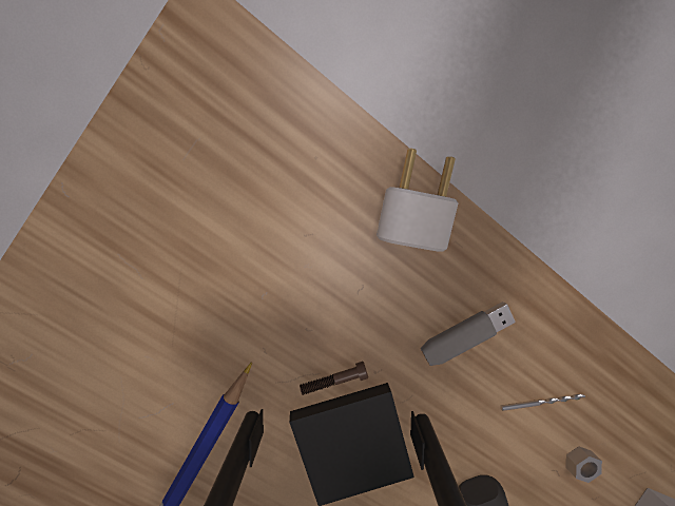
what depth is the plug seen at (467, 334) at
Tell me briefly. The plug seen at (467, 334) sits 182 mm from the camera.
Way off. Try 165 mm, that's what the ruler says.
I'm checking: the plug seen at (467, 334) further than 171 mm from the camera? no
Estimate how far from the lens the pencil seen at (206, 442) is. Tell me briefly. The camera is separated from the pencil seen at (206, 442) by 164 mm.
